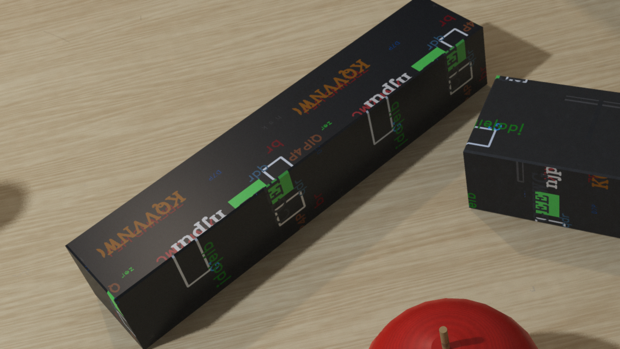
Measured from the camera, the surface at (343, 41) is 50.5 cm away.
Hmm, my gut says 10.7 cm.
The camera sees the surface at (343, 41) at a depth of 50.5 cm.
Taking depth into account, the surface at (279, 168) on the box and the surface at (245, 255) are 4.1 cm apart.
